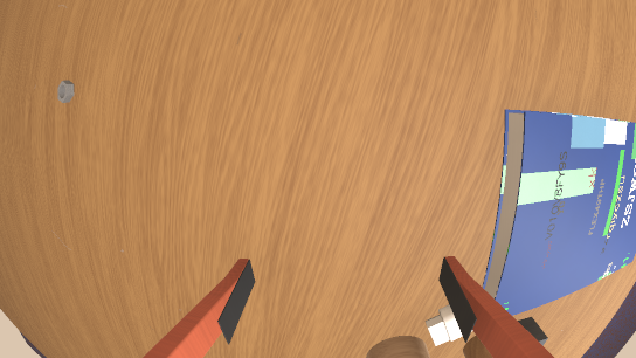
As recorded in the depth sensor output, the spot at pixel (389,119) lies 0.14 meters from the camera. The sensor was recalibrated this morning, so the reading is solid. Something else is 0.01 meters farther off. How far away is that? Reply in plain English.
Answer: Going by the figure you gave, it's 0.15 meters.
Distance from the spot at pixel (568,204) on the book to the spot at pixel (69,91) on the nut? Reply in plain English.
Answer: I get 0.38 meters.
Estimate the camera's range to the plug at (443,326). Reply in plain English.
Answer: The camera is 0.16 meters from the plug at (443,326).
